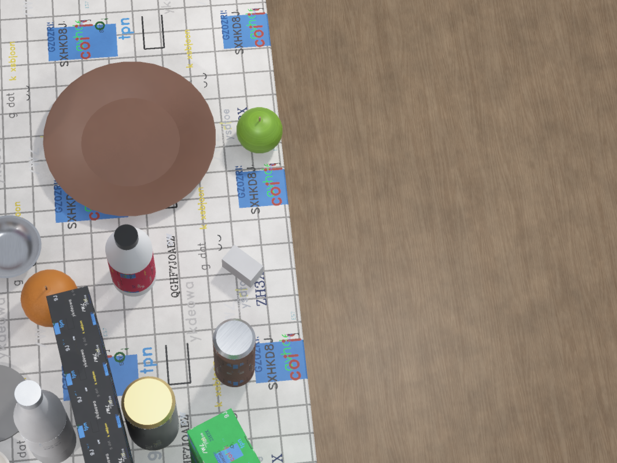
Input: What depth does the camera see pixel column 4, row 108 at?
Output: The distance from the camera to pixel column 4, row 108 is 6.5 feet.
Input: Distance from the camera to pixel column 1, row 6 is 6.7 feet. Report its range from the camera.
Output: The camera is separated from pixel column 1, row 6 by 6.7 feet.
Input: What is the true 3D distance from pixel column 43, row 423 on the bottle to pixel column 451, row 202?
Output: The 3D distance between pixel column 43, row 423 on the bottle and pixel column 451, row 202 comes to 4.9 feet.
